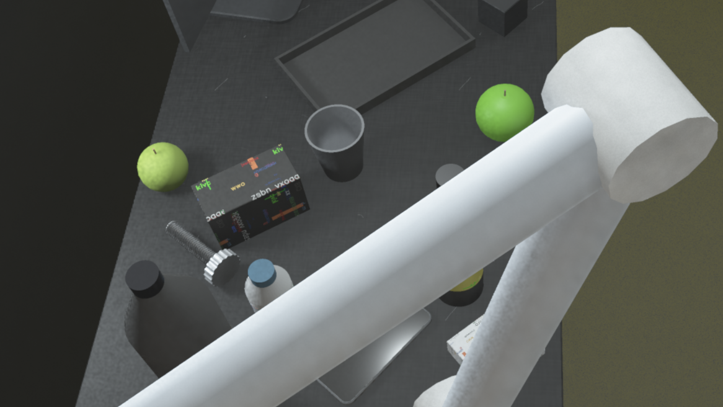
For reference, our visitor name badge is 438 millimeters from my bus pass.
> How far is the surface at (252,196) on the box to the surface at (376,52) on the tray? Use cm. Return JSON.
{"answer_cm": 33.3}
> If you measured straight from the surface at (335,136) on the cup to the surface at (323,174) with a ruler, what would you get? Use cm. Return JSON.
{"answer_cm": 5.4}
